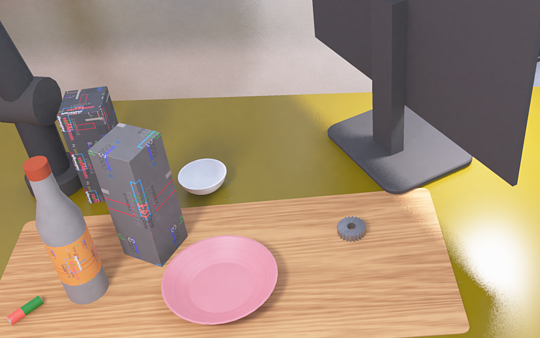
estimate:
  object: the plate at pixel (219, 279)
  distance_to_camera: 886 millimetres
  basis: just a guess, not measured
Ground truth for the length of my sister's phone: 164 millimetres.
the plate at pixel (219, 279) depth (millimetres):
917
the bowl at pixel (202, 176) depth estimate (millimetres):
1107
